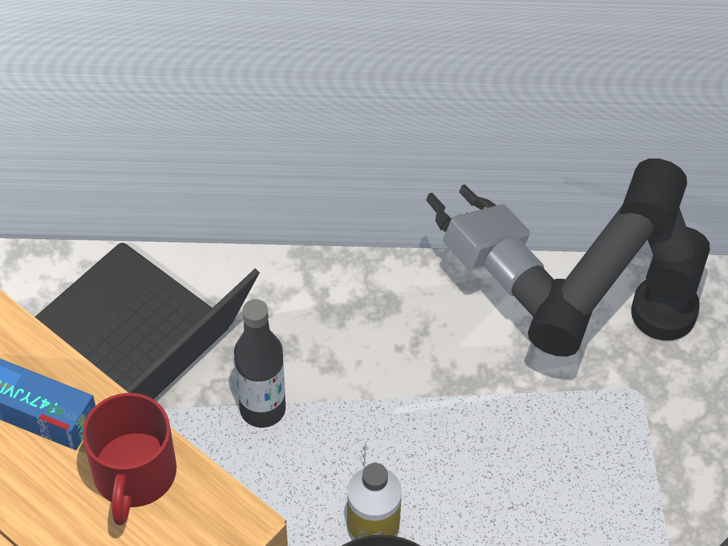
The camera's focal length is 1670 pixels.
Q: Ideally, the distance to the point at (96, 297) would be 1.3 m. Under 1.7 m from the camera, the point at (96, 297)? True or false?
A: false
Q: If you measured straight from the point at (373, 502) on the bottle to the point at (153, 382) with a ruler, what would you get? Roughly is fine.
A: around 0.3 m
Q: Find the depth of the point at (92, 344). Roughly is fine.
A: around 2.2 m
